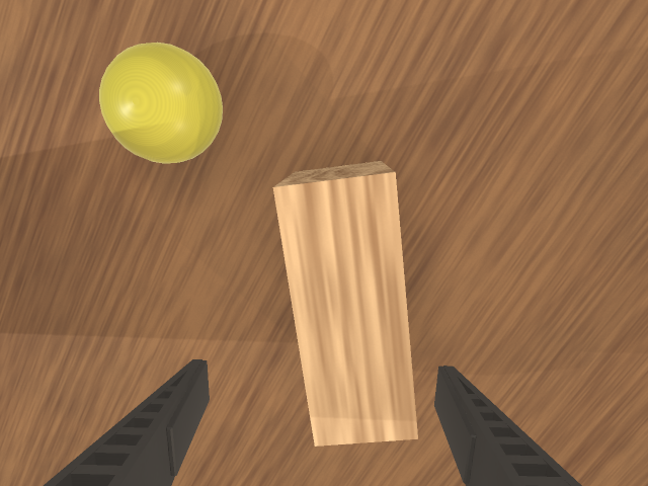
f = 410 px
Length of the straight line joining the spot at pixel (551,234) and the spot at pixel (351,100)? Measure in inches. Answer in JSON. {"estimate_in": 5.5}
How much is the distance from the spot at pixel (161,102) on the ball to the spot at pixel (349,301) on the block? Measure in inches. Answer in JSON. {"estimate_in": 4.7}
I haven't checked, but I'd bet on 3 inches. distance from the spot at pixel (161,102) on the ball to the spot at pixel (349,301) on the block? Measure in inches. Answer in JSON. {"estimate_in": 4.7}
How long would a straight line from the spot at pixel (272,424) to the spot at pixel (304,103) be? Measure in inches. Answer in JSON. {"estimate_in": 8.4}
